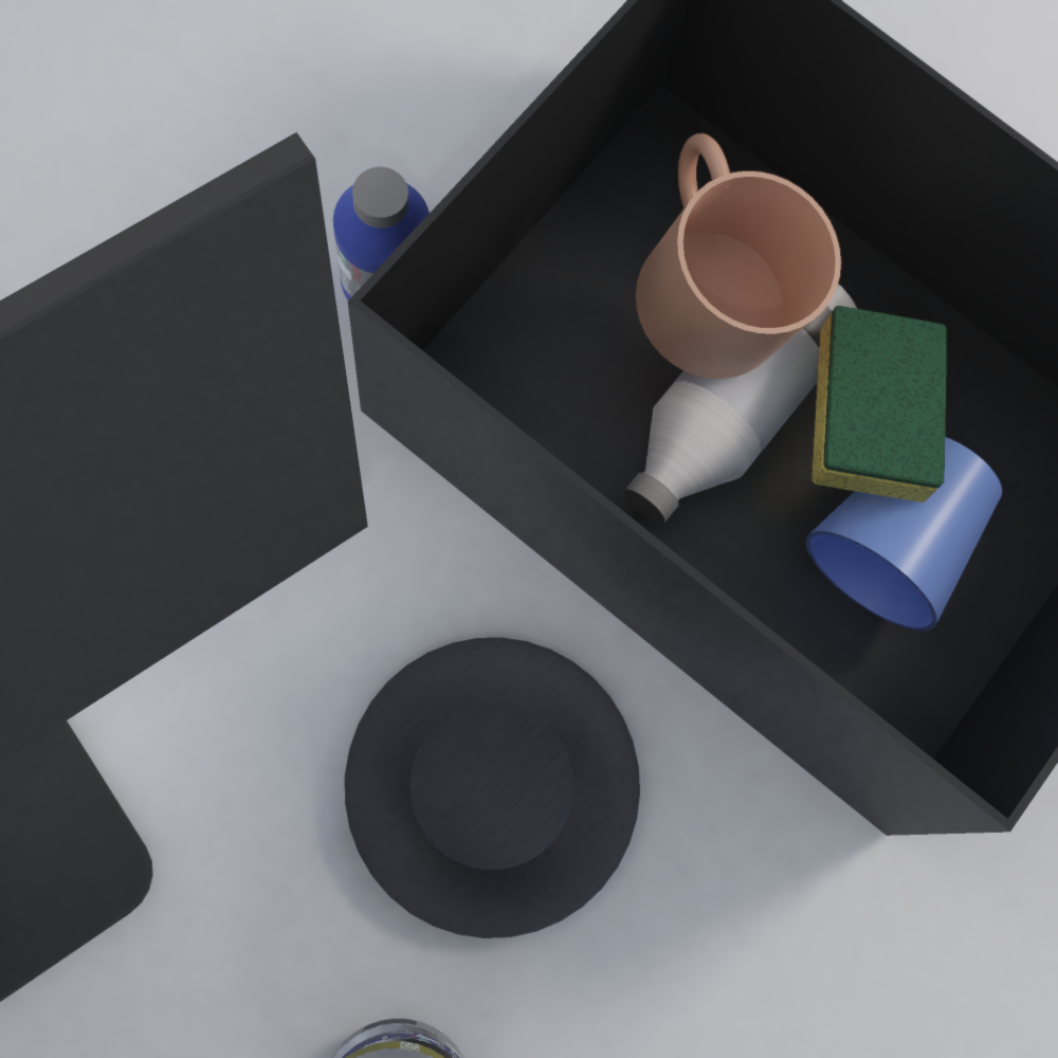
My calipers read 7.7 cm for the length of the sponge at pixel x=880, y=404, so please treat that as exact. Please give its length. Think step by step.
Physical size = 7.7 cm (from the question)
Answer: 7.7 cm
